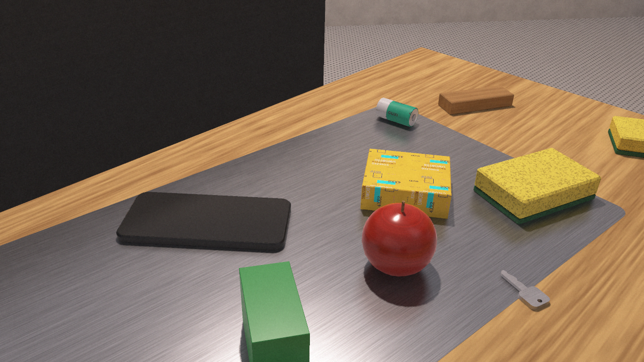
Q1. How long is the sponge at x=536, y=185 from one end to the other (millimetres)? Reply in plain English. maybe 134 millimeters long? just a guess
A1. It's about 117 millimeters long.

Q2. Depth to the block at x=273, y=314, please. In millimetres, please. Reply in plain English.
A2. Maybe 390 millimeters.

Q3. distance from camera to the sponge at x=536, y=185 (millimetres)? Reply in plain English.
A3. 586 millimeters or so.

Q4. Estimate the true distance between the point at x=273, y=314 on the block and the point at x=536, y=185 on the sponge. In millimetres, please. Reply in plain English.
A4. 329 millimeters or so.

